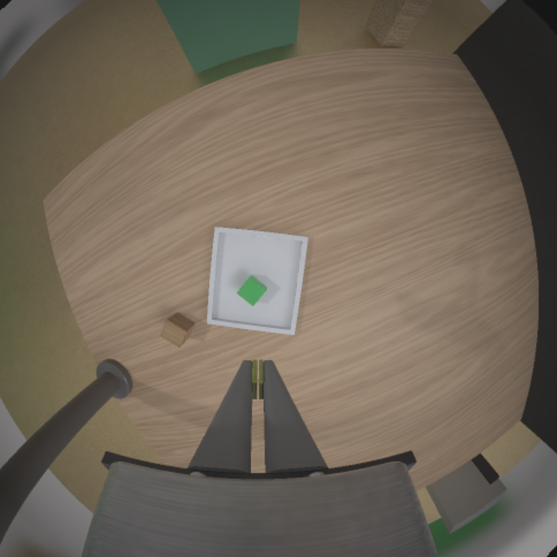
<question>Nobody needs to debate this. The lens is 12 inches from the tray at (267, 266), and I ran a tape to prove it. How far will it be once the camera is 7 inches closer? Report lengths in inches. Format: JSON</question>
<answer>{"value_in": 5}</answer>
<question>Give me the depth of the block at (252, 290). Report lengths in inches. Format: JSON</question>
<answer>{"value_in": 11.1}</answer>
